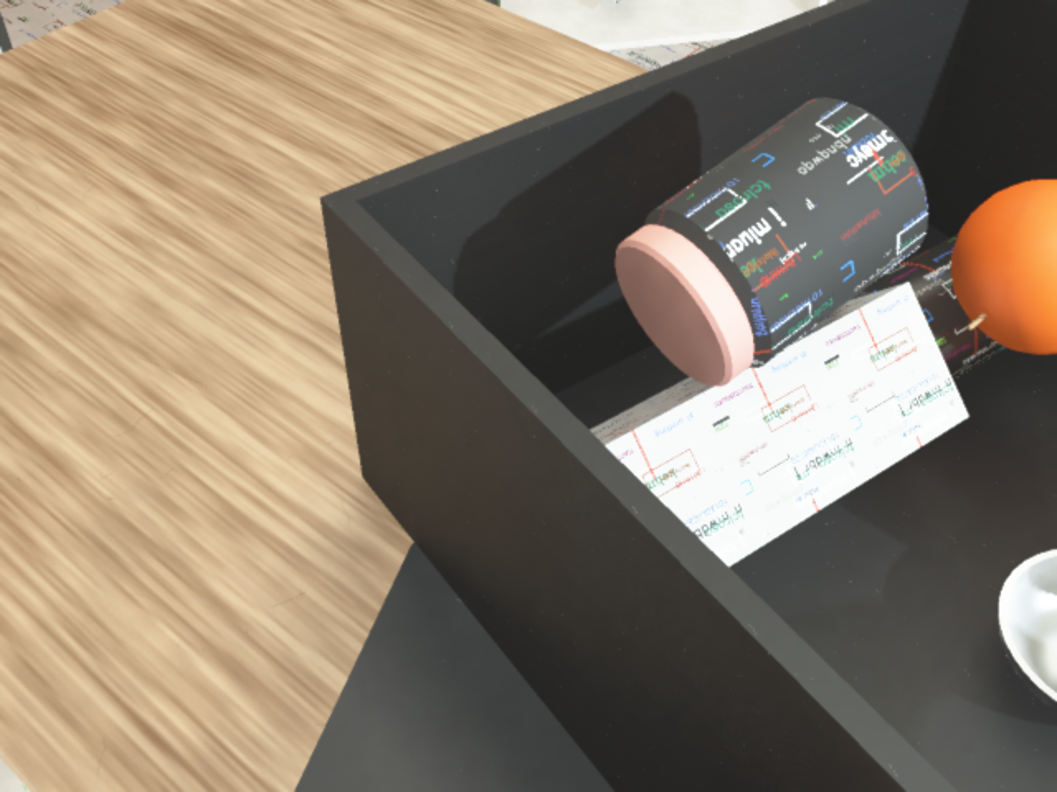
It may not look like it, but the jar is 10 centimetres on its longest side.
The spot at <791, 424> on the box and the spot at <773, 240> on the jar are 7 centimetres apart.
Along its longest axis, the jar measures 10 centimetres.
